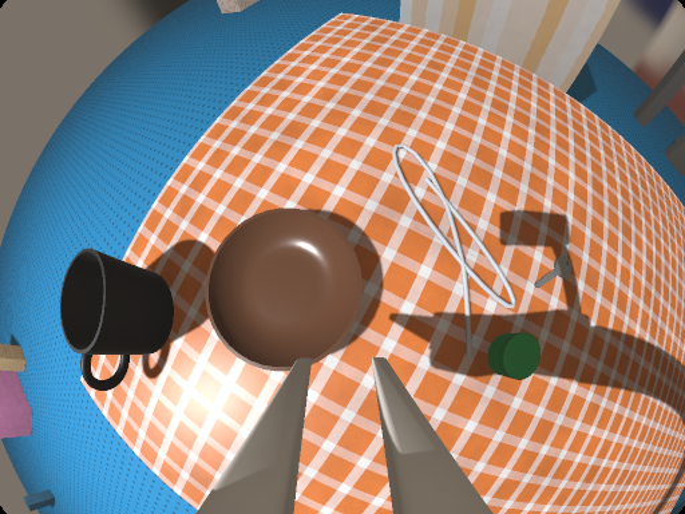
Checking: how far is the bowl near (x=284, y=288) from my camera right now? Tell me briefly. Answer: The camera is 196 millimetres from the bowl near (x=284, y=288).
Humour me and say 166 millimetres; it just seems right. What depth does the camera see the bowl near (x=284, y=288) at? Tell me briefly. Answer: The depth is 196 millimetres.
